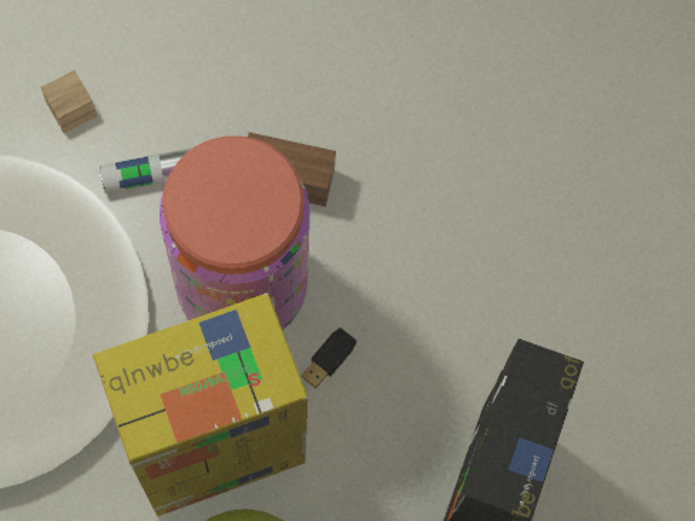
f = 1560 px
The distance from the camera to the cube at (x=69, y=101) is 39.4 inches.
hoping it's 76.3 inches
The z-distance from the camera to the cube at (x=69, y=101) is 39.4 inches.
